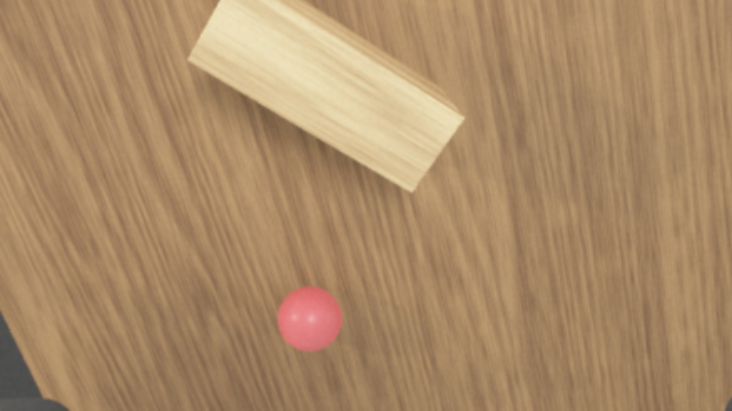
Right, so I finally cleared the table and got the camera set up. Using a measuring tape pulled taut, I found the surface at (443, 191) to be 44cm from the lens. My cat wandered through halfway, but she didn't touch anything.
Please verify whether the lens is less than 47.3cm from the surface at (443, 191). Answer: Yes.
